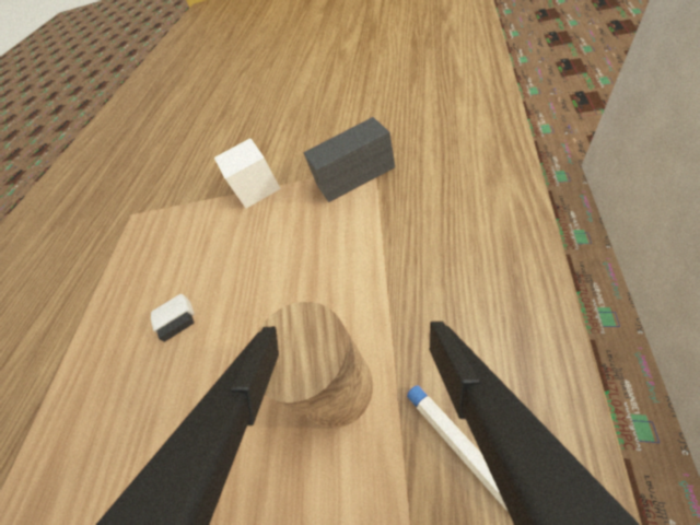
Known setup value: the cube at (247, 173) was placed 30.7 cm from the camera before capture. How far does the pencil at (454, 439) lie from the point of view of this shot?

approximately 17.8 cm

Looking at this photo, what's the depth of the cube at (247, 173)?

30.7 cm

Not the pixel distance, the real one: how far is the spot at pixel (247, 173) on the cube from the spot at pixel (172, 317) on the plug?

approximately 13.9 cm

